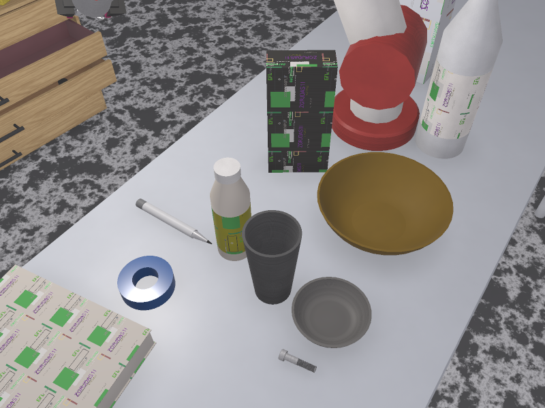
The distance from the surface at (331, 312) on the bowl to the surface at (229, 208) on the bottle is 0.174 meters.
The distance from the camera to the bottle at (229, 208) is 0.585 meters.
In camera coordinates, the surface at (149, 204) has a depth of 0.713 meters.
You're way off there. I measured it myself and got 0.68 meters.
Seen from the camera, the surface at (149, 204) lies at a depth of 0.68 meters.
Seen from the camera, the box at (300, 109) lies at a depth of 0.648 meters.
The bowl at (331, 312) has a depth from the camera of 0.579 meters.
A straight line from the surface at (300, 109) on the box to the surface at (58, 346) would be 0.391 meters long.
